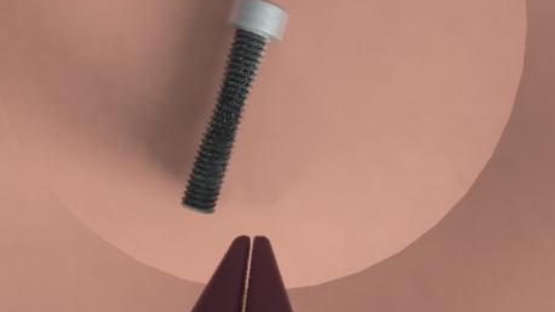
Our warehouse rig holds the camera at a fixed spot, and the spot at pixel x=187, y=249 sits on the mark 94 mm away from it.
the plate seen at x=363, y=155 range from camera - 93 mm
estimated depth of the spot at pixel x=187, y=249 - 94 mm
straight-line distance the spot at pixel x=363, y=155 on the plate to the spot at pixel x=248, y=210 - 22 mm
